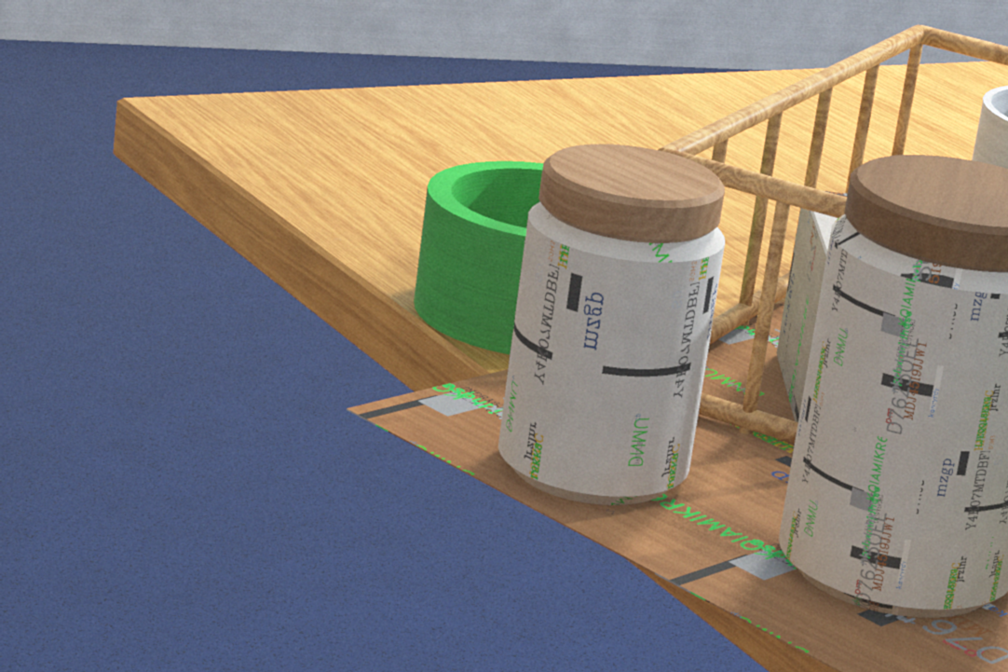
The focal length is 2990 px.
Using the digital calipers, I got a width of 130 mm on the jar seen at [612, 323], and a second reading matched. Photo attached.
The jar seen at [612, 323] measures 130 mm across.
